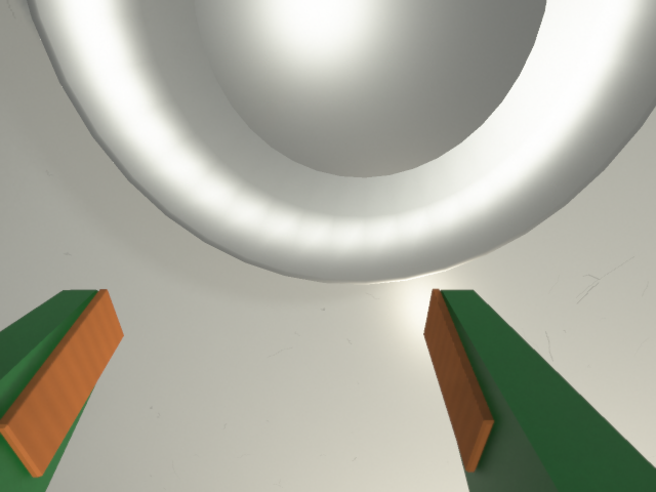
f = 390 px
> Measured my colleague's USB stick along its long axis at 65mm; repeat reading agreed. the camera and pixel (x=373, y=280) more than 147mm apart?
yes
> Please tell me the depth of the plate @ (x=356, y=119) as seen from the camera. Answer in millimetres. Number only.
173
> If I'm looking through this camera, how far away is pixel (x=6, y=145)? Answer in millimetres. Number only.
176
